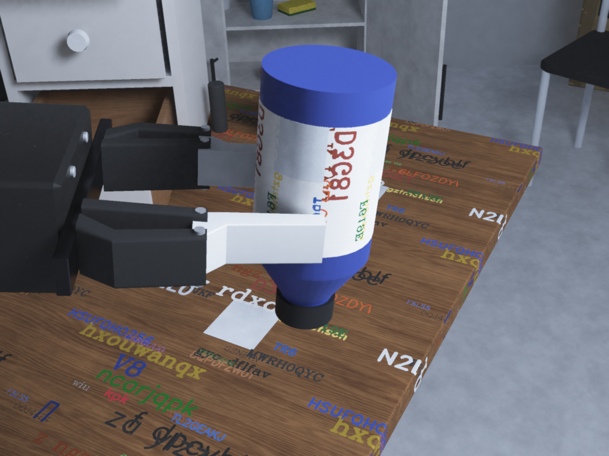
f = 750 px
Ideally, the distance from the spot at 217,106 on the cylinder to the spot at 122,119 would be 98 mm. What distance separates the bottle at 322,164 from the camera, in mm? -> 313
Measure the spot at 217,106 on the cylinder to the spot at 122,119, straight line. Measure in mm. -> 159
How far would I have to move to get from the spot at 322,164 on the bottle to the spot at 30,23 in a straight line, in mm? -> 761
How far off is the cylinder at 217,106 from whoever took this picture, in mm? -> 1179
